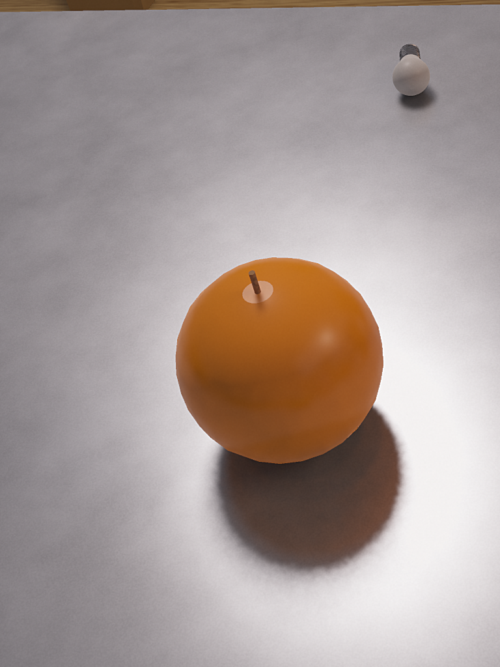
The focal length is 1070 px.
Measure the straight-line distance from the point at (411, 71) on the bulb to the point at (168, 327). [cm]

20.4

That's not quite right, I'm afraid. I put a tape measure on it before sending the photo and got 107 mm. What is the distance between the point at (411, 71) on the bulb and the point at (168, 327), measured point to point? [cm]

10.7

